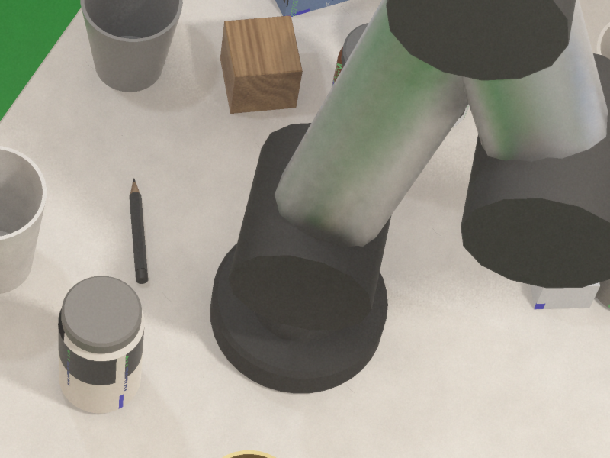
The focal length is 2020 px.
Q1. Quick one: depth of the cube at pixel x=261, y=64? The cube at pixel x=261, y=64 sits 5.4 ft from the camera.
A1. 5.4 ft

